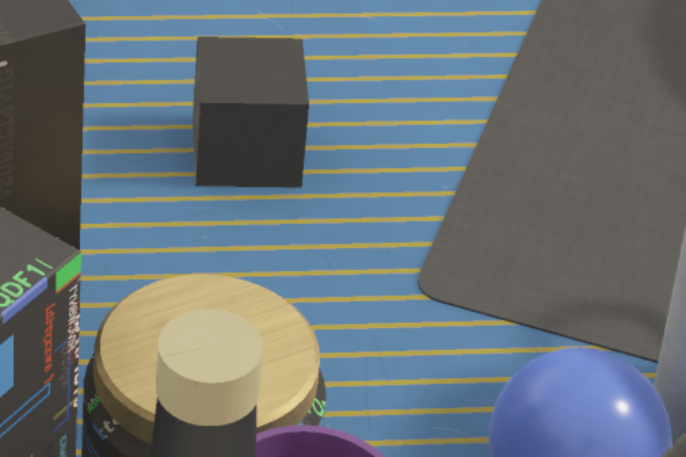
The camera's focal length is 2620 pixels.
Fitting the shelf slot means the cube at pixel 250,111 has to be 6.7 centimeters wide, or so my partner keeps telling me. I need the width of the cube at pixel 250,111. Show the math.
Depth: about 113.3 cm
Edges: (193, 111), (308, 111)
Size in the image = 308 - 193 = 115 px
Actual size = depth * size in the image / focal length = 113.3 * 115 / 2620 = 5.0 cm
